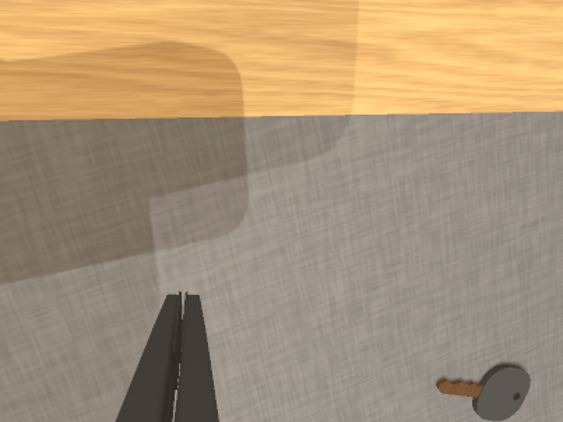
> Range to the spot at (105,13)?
roughly 14.7 cm
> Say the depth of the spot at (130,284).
roughly 17.9 cm
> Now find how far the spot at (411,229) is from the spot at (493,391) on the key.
roughly 9.3 cm
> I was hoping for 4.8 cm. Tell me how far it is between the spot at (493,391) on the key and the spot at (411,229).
roughly 9.3 cm
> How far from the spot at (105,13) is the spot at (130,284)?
roughly 8.3 cm
